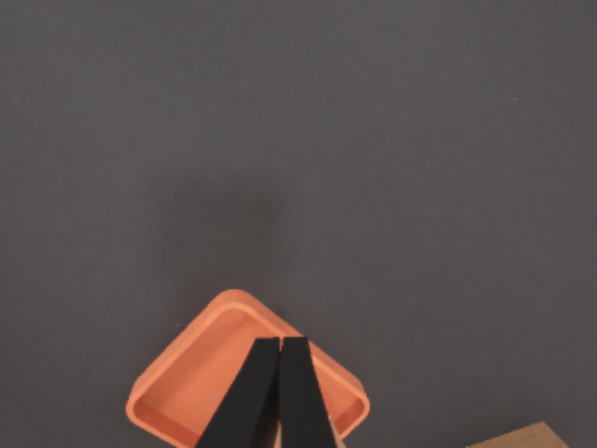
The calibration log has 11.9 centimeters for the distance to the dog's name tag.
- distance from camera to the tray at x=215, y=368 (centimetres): 20.3
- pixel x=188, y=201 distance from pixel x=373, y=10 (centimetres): 11.5
